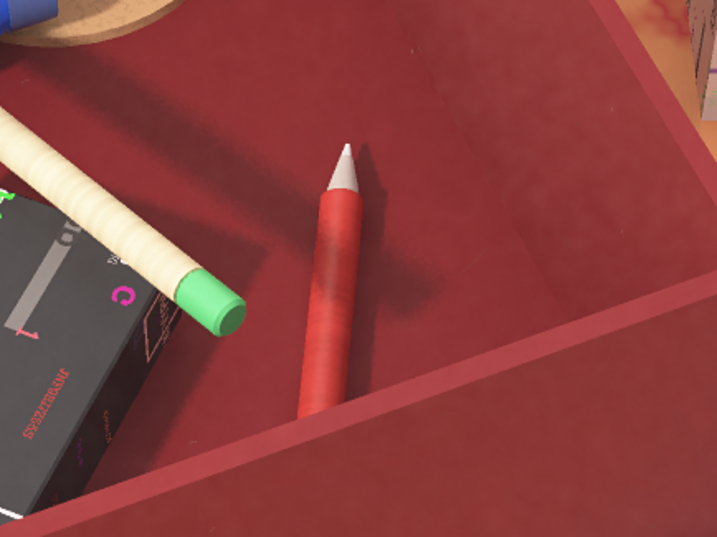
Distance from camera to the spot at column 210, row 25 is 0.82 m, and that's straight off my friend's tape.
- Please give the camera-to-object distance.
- It's 0.82 m away.
